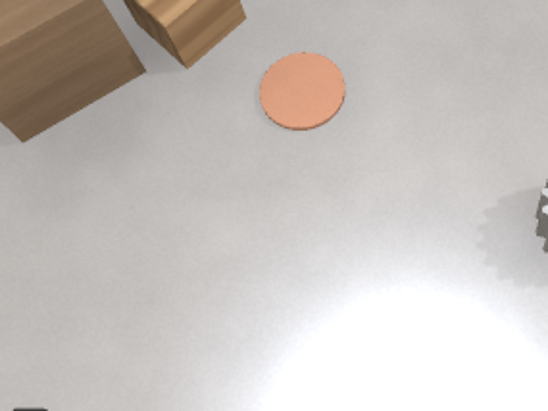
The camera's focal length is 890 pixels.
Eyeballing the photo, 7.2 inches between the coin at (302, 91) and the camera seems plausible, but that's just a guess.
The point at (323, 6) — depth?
About 10 inches.
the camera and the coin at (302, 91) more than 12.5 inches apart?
No.
